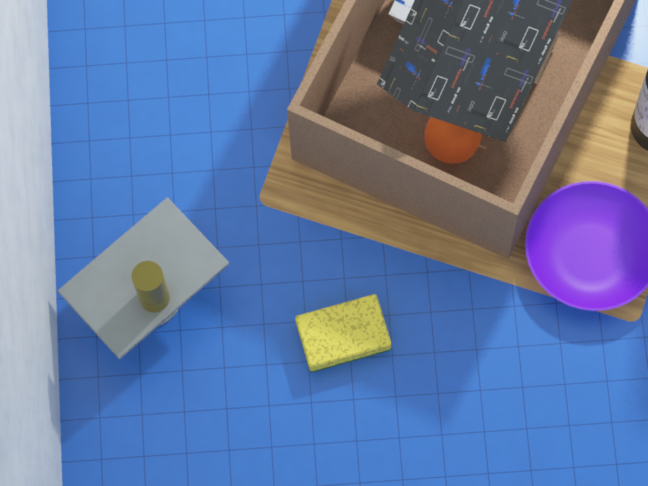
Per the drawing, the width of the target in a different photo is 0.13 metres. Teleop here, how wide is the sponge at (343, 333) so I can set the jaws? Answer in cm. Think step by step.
Distance ≈ 256.9 cm
Endpoints: (335, 305), (351, 361)
Size in the image = √((351 − 335)² + (361 − 305)²) = 58 px
Focal length ≈ 2120 px
True size = distance × size in the image / focal length = 256.9 × 58 / 2120 = 7.0 cm
